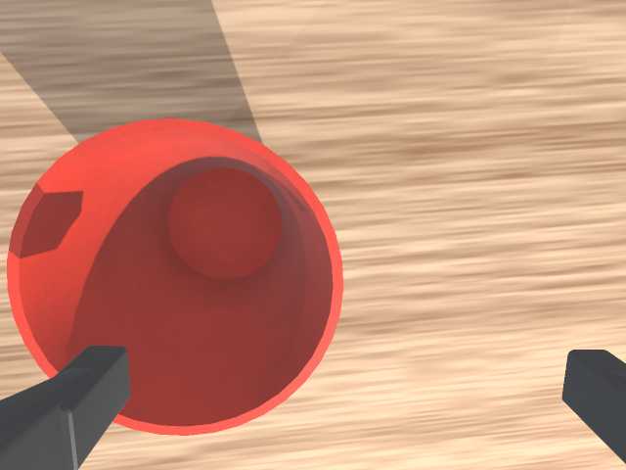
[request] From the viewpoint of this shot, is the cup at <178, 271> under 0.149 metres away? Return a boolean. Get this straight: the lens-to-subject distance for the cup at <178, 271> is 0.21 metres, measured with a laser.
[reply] false
